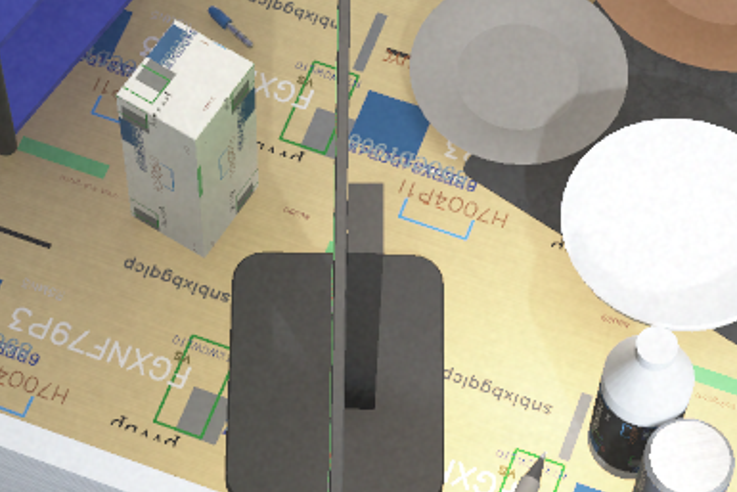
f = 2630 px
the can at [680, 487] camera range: 6 ft.
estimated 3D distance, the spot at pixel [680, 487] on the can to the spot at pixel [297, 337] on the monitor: 1 ft.
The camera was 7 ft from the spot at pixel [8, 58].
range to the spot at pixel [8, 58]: 7 ft.
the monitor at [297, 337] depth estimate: 7 ft.
